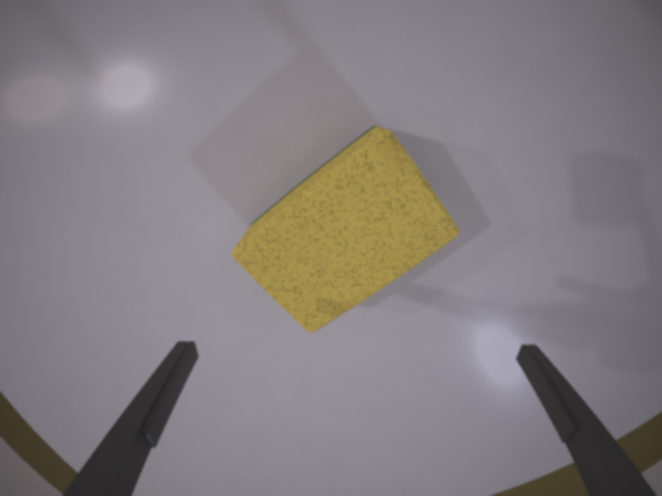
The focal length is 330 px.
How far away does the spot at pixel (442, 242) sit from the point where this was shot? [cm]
Depth: 13.8 centimeters.
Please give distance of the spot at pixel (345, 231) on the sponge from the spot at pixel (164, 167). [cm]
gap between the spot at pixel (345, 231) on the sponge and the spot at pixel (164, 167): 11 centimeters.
I get 11 centimeters.
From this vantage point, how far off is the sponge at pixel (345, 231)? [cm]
13.8 centimeters from the camera.
